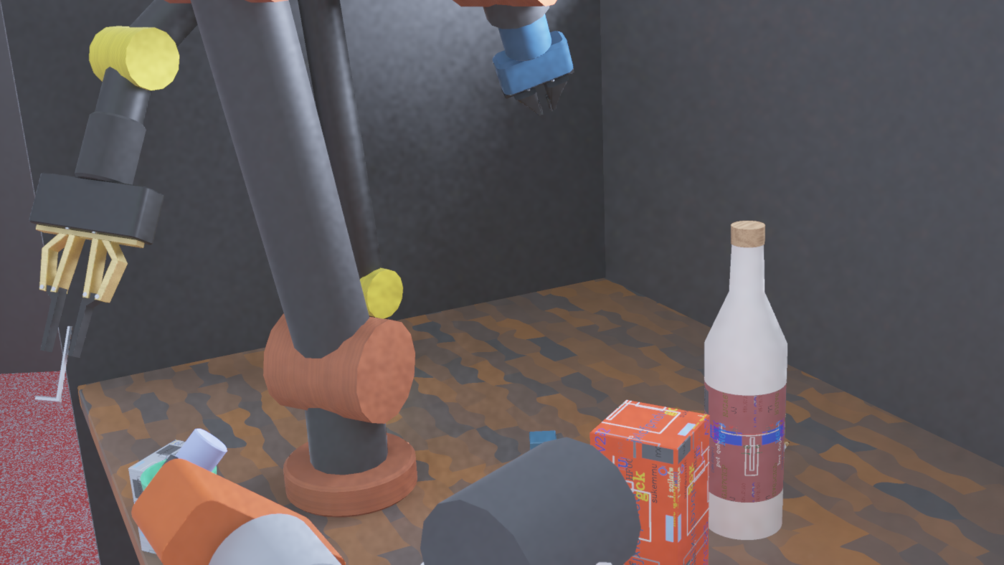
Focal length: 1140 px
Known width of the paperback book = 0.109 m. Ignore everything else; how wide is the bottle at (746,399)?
0.074 m.
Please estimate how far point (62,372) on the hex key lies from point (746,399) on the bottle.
0.687 m.
